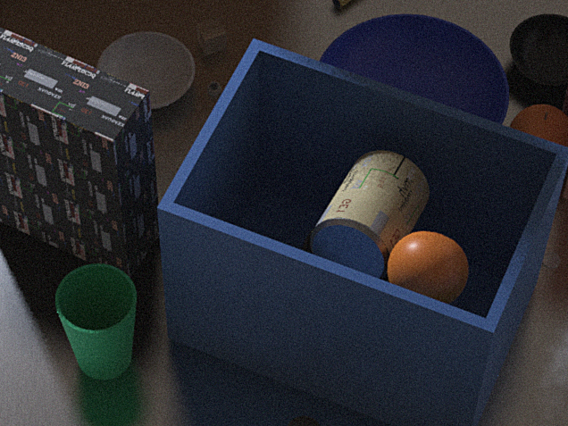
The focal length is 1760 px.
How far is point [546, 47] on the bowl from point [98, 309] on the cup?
0.57 metres.
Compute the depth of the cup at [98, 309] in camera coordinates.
1.63 metres.
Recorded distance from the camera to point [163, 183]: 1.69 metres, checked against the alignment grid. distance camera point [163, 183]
1.69 metres.
